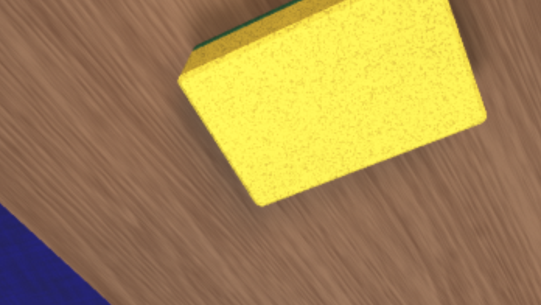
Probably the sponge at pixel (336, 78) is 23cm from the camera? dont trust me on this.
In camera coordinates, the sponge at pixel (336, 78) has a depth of 24.6cm.
